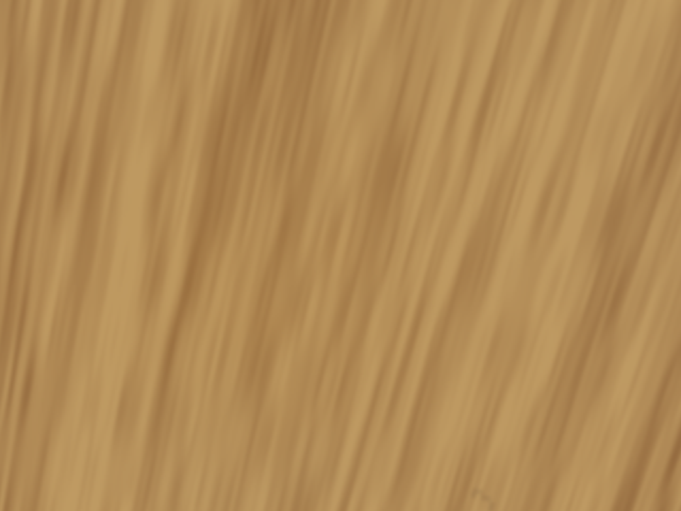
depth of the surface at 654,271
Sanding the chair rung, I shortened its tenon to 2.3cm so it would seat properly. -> 13.9cm
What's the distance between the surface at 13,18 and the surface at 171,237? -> 3.1cm
